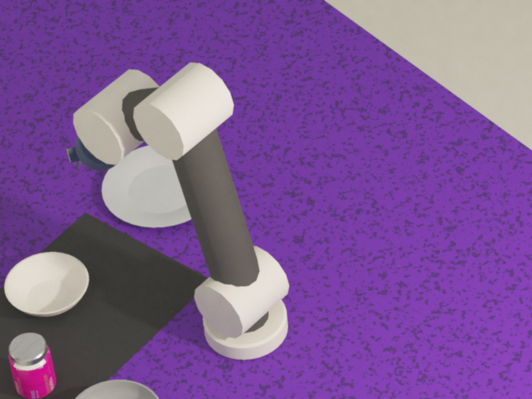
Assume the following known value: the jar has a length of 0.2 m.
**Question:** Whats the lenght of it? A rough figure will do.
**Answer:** I'll go with the given 0.2 m.

